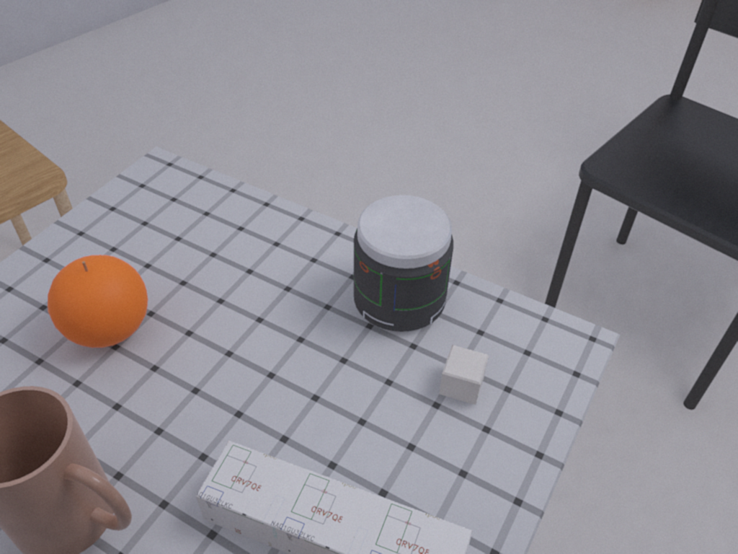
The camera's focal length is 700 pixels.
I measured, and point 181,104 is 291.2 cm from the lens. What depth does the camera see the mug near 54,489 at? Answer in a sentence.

The mug near 54,489 is at a depth of 54.4 cm.

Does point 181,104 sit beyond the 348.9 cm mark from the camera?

nope

